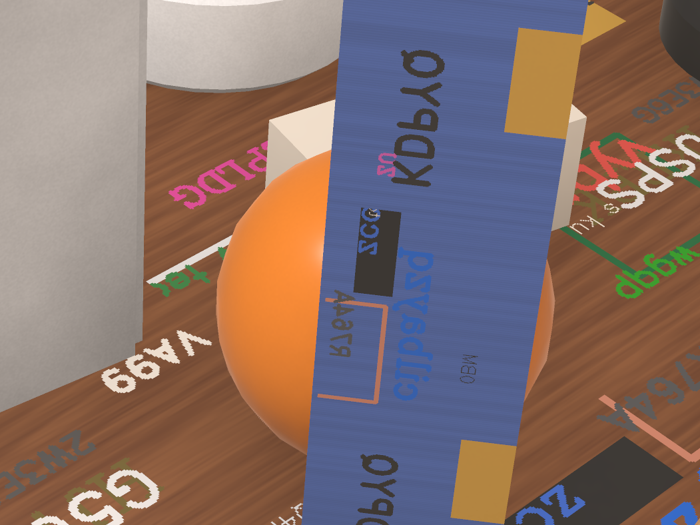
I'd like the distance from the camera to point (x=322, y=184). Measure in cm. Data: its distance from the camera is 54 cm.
54
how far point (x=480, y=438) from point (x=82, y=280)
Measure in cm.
14.8
